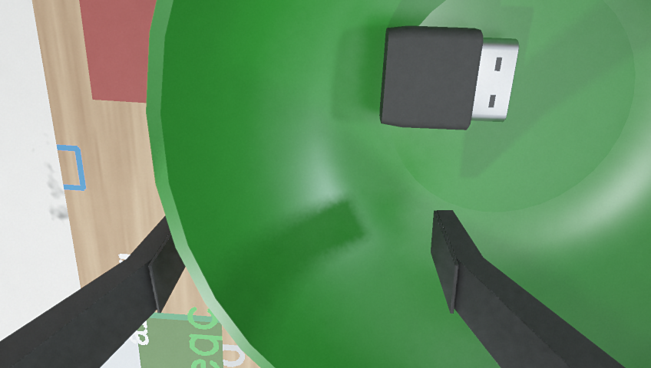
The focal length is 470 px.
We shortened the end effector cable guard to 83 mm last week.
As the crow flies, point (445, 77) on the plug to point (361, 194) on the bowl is 46 mm.
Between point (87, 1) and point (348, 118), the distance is 87 mm.
